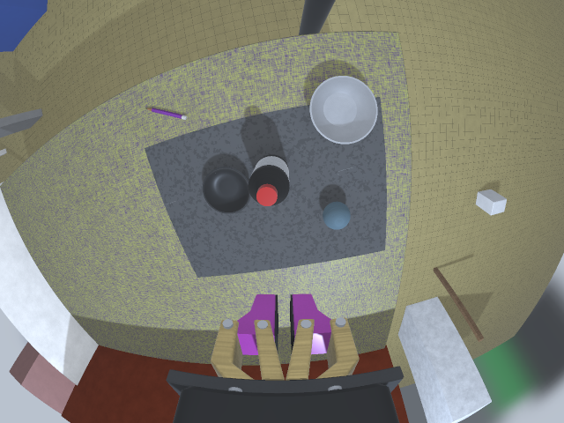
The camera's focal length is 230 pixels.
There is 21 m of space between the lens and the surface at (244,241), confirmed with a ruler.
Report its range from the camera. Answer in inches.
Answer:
About 20.6 inches, going by the photo. Is 21 m a typo?
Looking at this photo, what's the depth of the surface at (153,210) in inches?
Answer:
~19.4 inches
